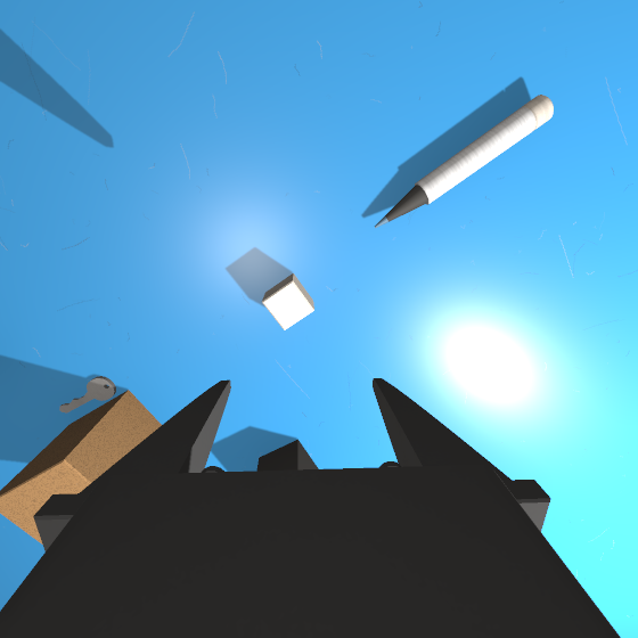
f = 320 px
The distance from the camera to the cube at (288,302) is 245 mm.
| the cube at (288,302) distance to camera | 245 mm |
